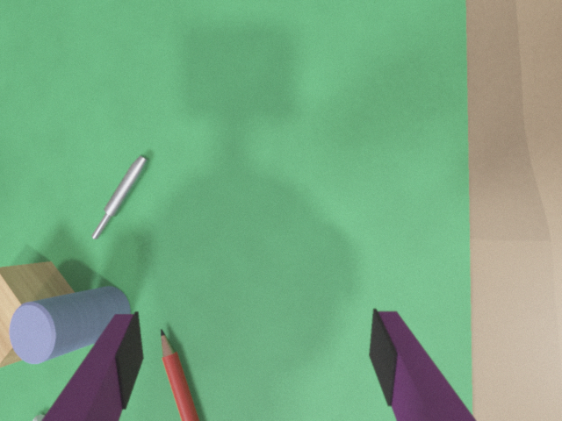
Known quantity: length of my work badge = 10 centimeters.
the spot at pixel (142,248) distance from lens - 24 centimeters.
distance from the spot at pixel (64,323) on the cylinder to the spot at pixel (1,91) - 17 centimeters.
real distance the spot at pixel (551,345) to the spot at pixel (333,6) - 17 centimeters.
